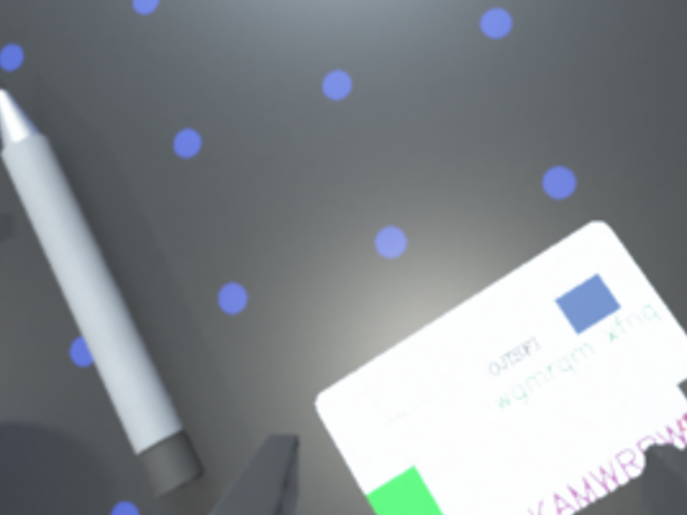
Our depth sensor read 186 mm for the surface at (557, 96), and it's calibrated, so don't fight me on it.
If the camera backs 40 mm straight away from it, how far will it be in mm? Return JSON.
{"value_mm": 226}
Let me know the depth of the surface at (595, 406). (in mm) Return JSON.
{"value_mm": 181}
